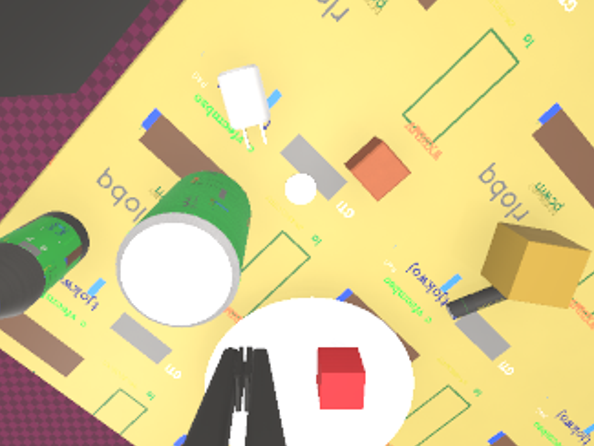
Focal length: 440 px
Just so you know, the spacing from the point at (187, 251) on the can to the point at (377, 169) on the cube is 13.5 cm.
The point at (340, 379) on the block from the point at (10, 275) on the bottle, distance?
Roughly 21.8 cm
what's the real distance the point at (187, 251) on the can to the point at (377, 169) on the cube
13.5 cm
